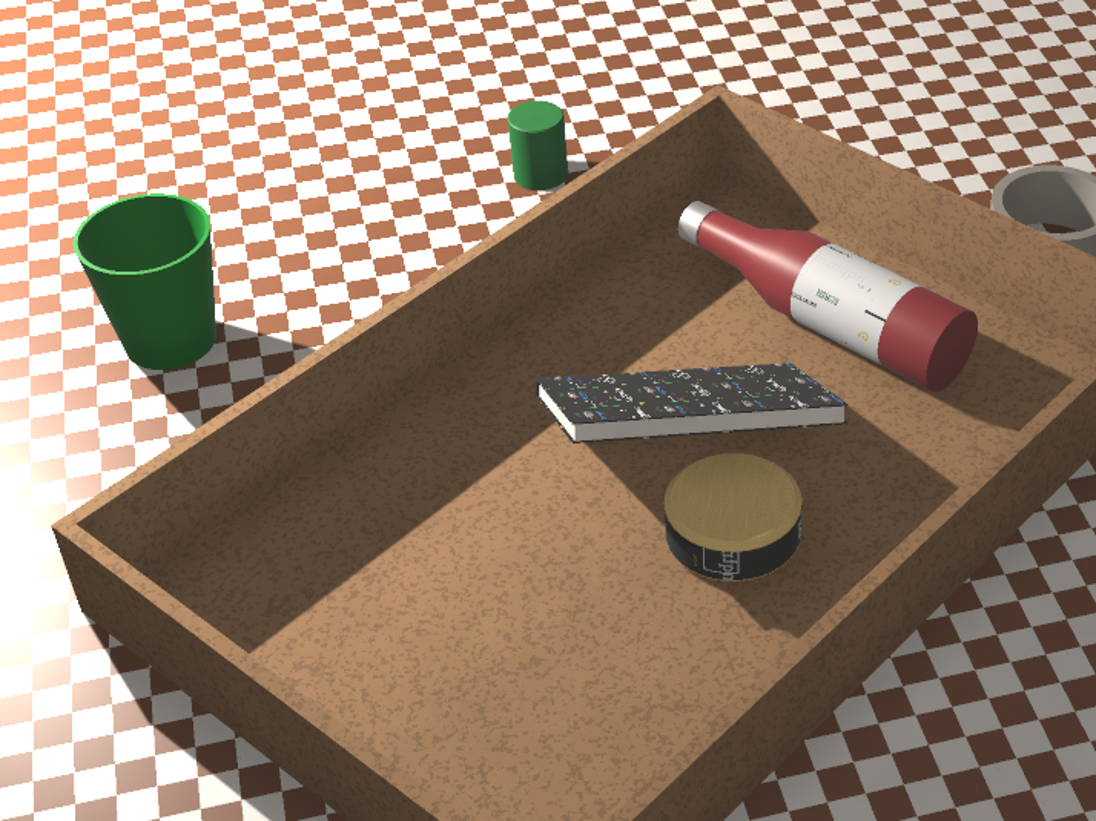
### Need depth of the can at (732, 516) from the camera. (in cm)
Approx. 118.4 cm

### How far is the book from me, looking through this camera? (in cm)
Approx. 121.5 cm

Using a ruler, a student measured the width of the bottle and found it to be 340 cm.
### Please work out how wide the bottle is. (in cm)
I think there's been a mix-up: it looks like 5.8 cm, not 340 cm.

